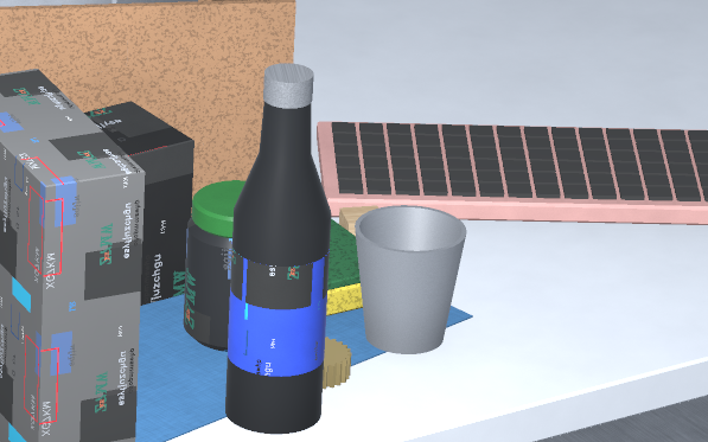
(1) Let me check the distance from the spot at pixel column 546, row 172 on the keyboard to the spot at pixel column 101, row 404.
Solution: From the spot at pixel column 546, row 172 on the keyboard to the spot at pixel column 101, row 404 it is 0.52 m.
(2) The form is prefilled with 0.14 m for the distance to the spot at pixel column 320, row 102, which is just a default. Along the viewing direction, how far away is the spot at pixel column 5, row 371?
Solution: In camera coordinates, the spot at pixel column 5, row 371 has a depth of 3.45 m.
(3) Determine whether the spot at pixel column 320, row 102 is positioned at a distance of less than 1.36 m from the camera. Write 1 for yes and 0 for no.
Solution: 0
